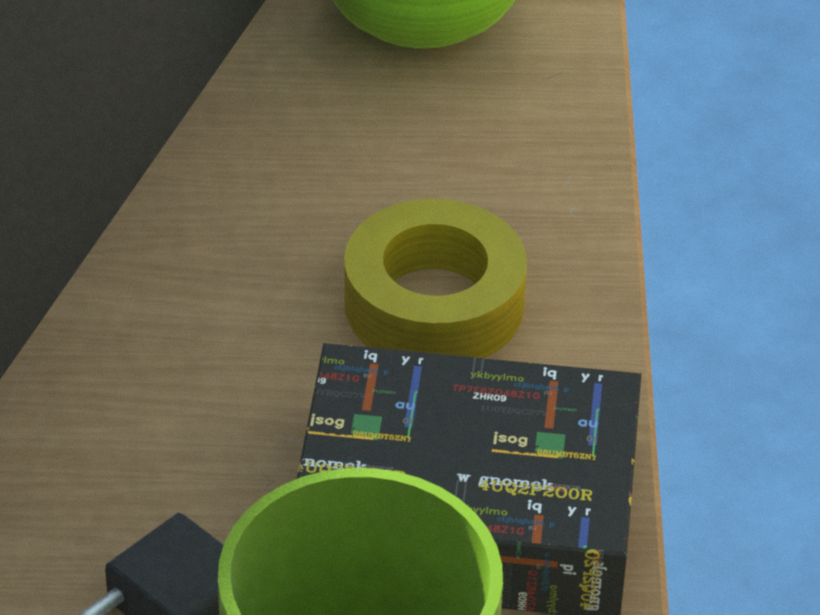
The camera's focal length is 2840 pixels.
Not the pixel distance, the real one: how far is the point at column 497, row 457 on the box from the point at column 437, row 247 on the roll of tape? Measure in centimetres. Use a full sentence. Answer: Going straight from the point at column 497, row 457 on the box to the point at column 437, row 247 on the roll of tape covers 10.9 centimeters.
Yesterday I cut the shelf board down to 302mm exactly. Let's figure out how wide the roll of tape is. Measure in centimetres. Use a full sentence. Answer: The width of the roll of tape is 5.5 centimeters.
